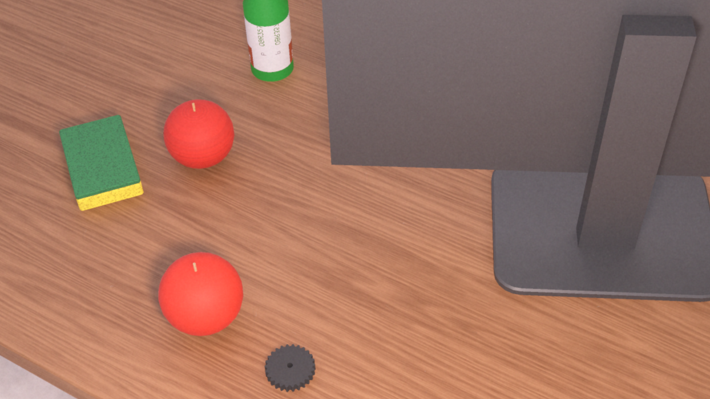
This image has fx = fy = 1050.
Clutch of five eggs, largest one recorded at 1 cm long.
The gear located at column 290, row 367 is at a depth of 94.9 cm.
